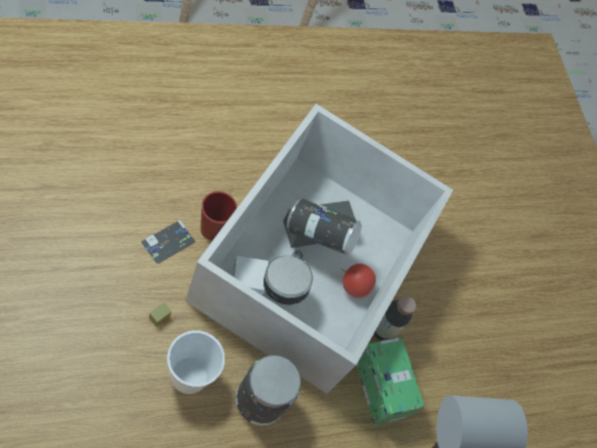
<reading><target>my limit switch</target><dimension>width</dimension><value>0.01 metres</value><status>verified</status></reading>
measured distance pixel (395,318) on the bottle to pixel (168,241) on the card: 0.44 metres
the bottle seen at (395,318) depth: 1.38 metres
